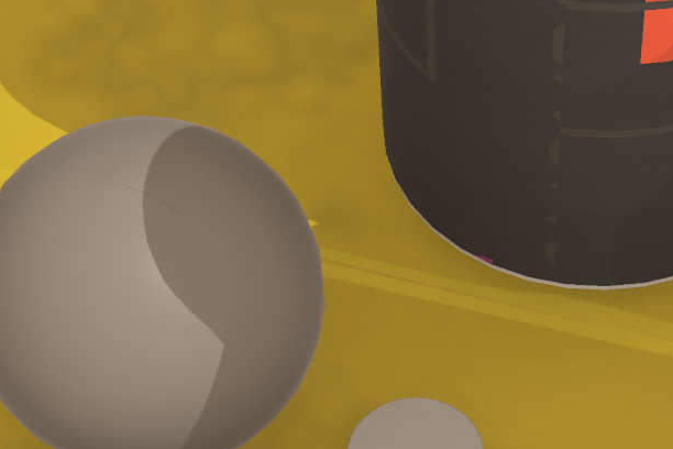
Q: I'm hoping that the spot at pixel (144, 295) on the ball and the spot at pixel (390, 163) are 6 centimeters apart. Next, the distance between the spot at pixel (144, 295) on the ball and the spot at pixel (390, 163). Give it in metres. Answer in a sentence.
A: I'd say 0.073 m.
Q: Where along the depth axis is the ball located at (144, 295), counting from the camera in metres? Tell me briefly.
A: About 0.272 m from the camera.
